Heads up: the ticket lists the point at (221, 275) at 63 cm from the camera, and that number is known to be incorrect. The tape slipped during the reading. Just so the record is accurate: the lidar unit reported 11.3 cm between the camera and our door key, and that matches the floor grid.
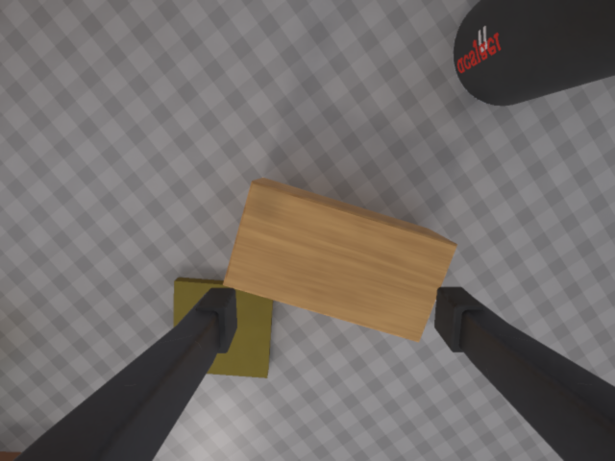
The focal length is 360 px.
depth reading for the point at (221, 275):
20.4 cm
